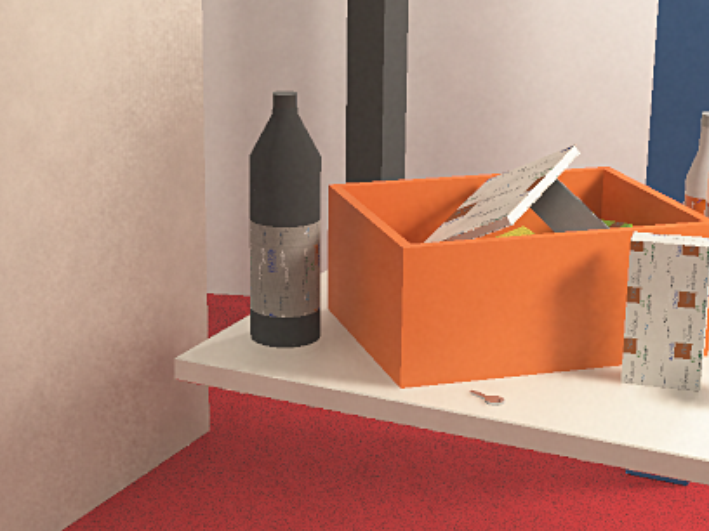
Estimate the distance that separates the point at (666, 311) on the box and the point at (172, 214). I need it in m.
1.72

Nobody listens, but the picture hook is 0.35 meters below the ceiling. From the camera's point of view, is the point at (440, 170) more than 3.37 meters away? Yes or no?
yes

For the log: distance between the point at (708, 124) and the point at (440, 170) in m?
2.21

